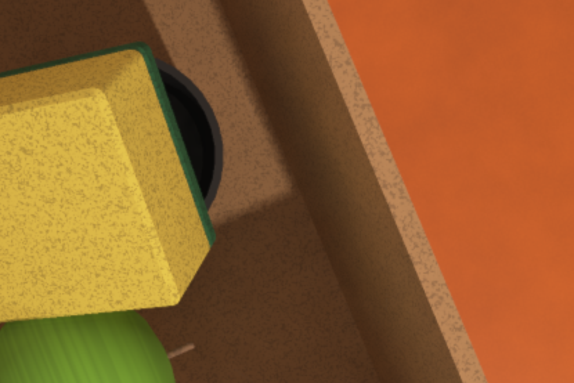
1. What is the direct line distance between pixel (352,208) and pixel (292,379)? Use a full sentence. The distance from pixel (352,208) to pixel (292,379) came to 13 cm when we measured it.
A string stretched from pixel (352,208) to pixel (292,379) would measure 13 cm.
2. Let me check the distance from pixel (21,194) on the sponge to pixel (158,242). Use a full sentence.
The straight-line distance between pixel (21,194) on the sponge and pixel (158,242) is 4.4 cm.
